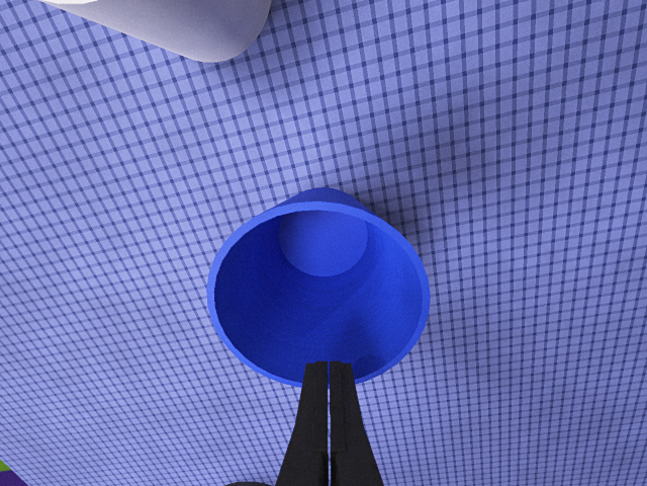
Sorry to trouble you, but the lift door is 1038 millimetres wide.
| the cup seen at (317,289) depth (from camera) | 189 millimetres. |
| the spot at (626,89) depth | 154 millimetres. |
